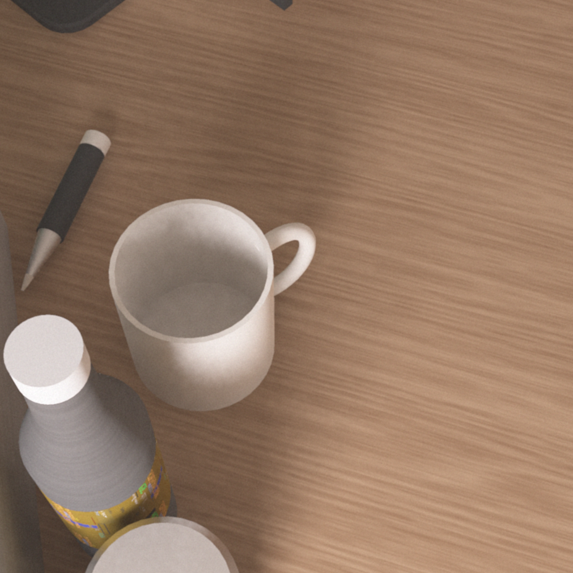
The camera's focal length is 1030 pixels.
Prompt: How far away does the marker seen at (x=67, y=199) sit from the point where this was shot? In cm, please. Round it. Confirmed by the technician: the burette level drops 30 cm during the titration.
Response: Estimated at 67 cm.

